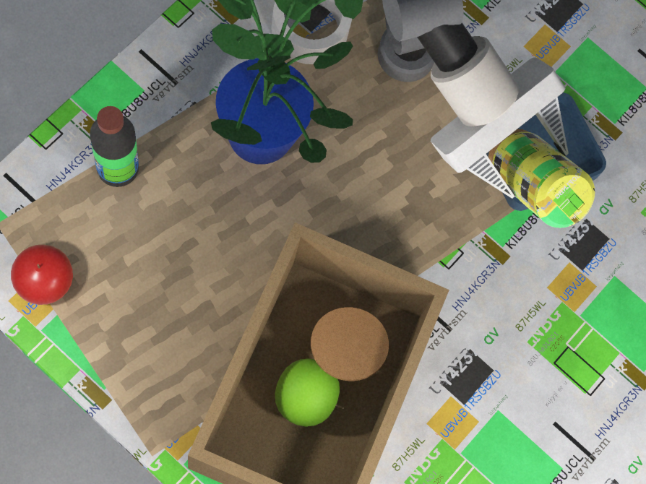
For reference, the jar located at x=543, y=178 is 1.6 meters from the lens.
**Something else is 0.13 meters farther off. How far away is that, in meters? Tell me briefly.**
Going by the figure you gave, it's 1.73 meters.

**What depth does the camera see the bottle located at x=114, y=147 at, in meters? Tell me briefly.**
Depth: 1.86 meters.

